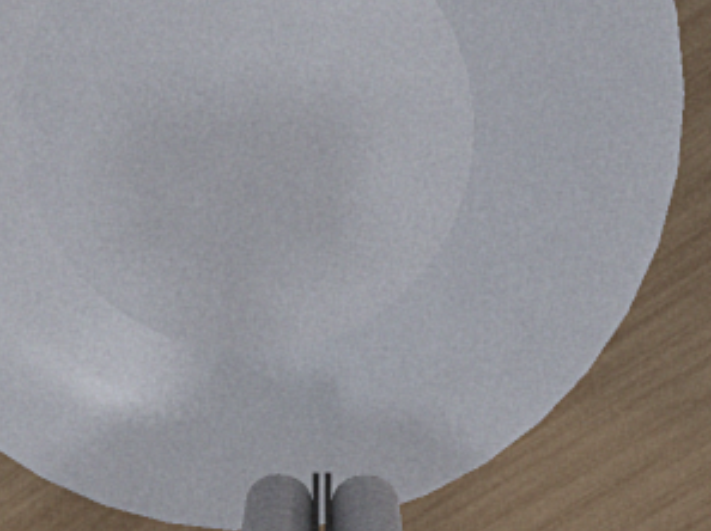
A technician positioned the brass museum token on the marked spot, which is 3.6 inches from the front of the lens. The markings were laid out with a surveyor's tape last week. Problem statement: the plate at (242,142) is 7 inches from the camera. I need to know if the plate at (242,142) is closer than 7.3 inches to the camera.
yes
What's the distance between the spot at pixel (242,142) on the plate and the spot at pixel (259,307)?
1.4 inches
